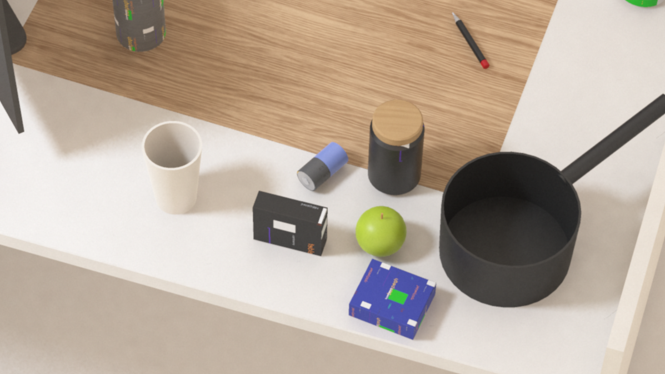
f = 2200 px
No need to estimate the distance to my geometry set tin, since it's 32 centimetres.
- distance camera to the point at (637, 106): 287 centimetres.
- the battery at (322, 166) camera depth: 277 centimetres.
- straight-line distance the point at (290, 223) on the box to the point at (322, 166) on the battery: 11 centimetres.
